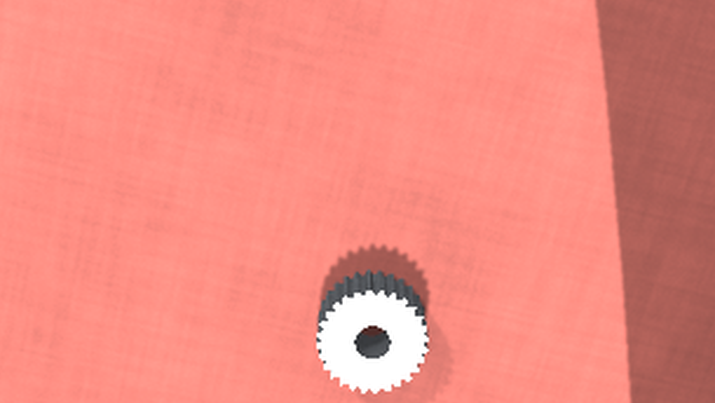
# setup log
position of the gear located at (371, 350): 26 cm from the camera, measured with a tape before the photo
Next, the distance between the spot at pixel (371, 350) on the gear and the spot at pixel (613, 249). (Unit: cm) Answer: about 5.7 cm
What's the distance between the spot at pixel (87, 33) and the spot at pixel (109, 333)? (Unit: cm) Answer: about 6.6 cm
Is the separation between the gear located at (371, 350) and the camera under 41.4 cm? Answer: yes
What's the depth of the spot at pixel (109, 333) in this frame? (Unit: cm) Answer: about 26.7 cm
